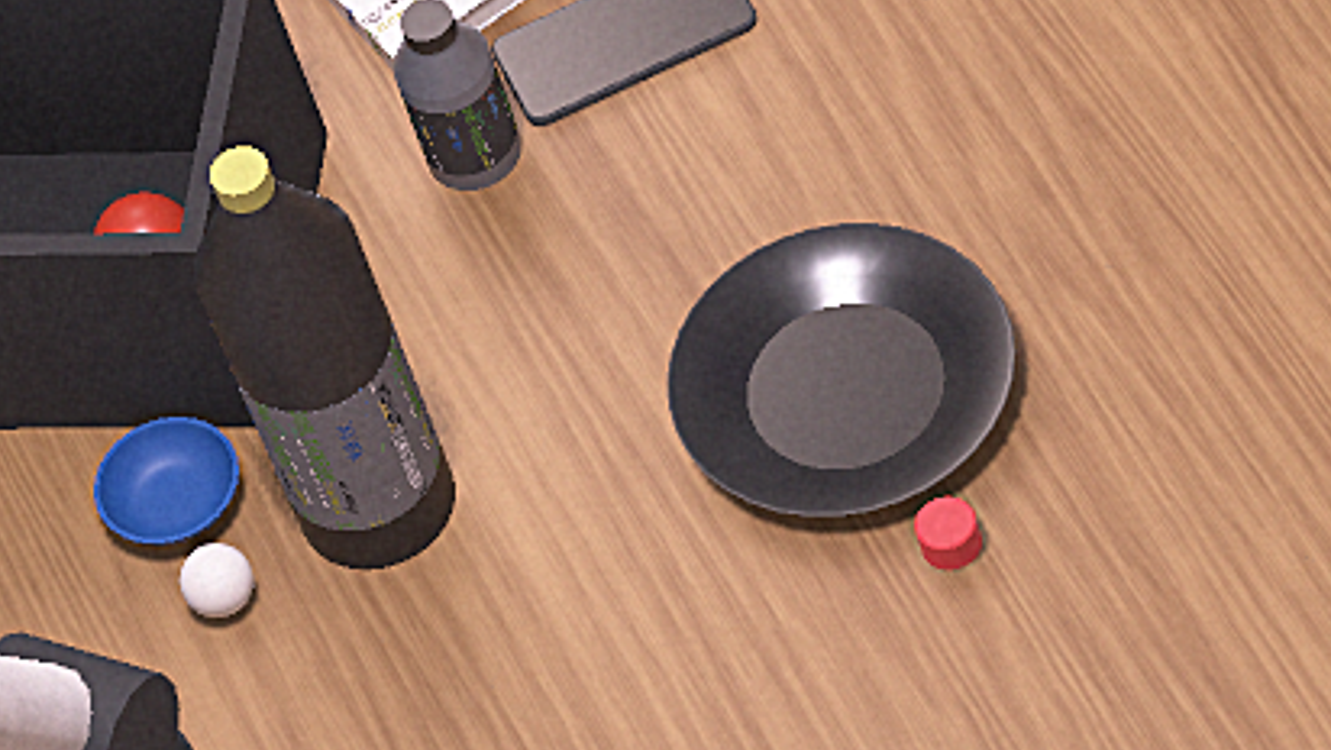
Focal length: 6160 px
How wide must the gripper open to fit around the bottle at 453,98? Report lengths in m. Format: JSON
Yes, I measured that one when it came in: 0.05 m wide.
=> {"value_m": 0.05}
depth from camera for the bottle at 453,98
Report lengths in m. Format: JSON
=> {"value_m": 3.28}
